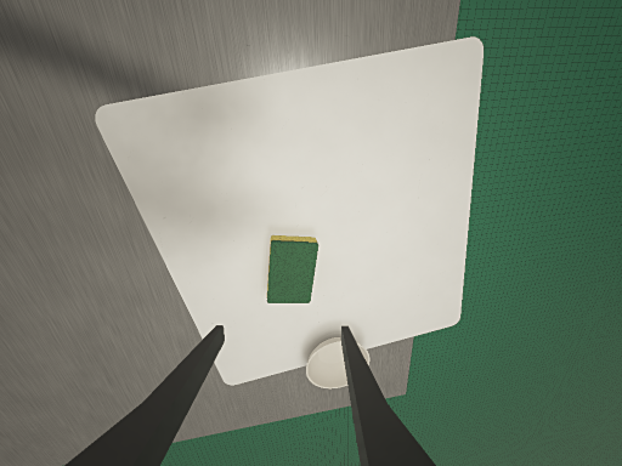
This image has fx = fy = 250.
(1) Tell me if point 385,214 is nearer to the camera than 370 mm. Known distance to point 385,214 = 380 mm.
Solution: No
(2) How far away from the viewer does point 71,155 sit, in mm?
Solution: That's 289 mm.
